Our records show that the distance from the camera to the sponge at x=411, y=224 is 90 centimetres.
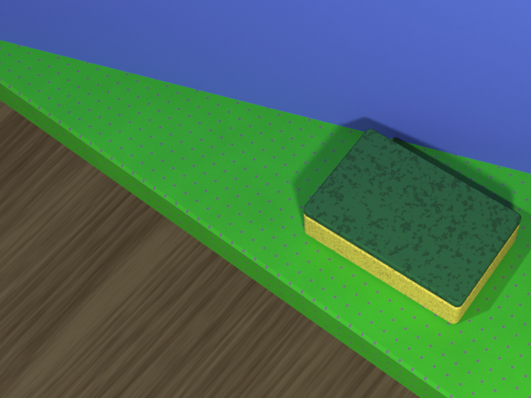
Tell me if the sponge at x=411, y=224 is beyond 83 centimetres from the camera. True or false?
true
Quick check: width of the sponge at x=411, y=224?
10 centimetres
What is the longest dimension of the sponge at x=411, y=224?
14 centimetres
